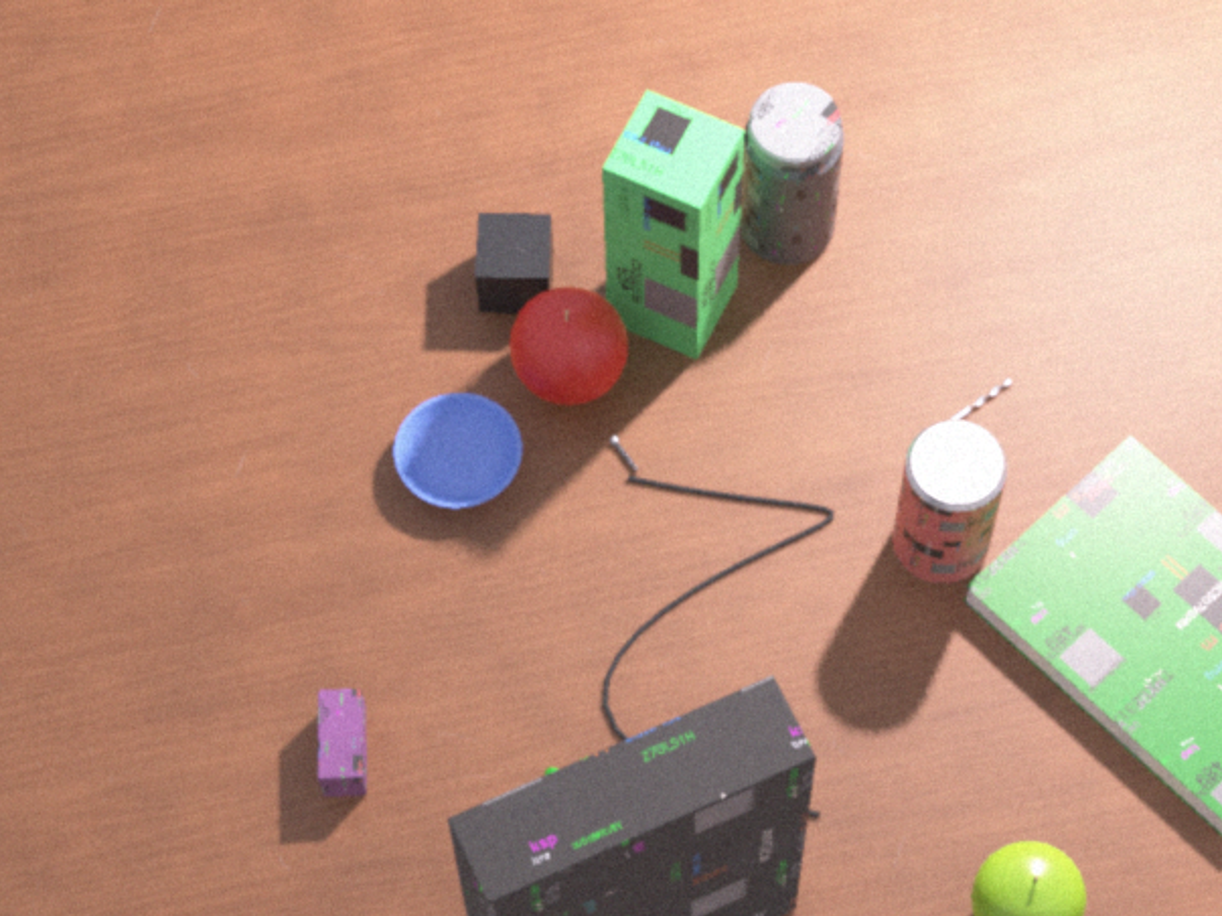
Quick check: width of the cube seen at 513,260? 0.05 m.
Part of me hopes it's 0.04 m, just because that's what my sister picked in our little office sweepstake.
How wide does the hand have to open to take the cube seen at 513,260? 0.05 m.
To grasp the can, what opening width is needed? 0.06 m.
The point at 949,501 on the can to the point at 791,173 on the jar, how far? 0.26 m.
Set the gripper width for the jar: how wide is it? 0.07 m.
